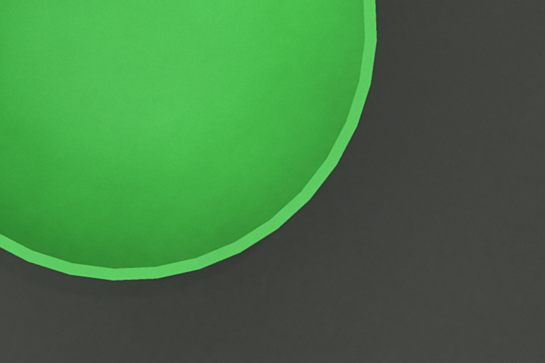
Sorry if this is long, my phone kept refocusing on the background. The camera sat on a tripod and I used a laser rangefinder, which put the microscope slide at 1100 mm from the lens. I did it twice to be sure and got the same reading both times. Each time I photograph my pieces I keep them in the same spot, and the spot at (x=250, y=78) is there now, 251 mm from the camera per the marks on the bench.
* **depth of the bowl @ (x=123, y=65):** 251 mm
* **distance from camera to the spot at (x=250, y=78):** 251 mm
